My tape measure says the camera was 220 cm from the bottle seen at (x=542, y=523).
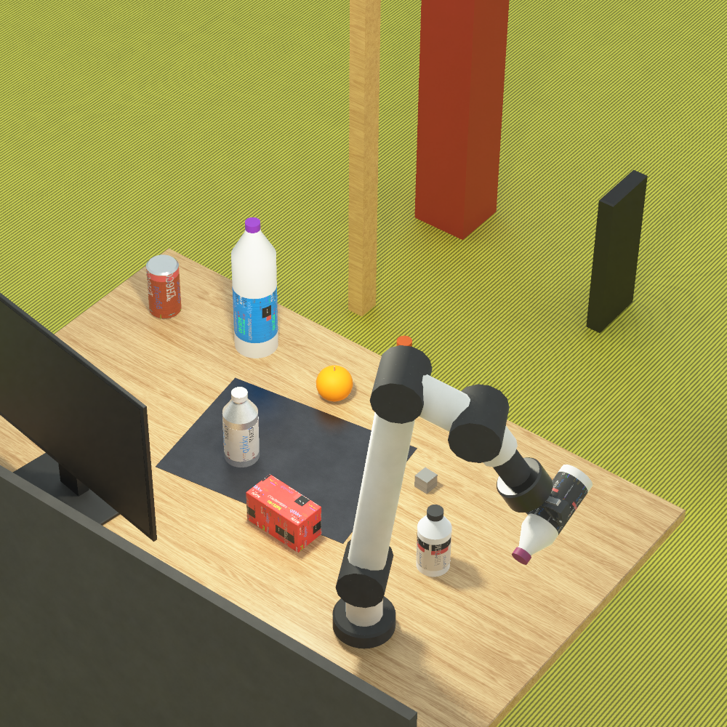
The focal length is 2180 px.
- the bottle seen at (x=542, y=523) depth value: 220 cm.
